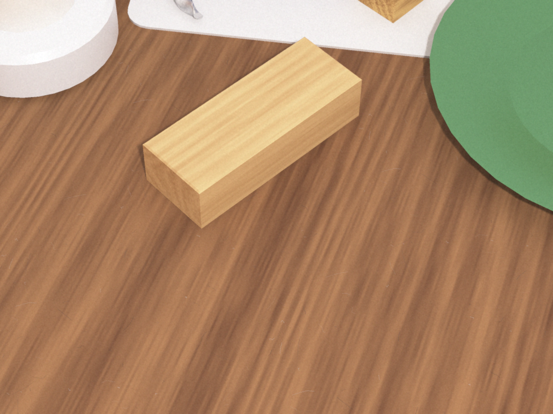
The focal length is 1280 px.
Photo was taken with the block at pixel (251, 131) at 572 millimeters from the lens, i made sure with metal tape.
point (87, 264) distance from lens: 559 millimeters
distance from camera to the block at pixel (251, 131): 572 millimeters
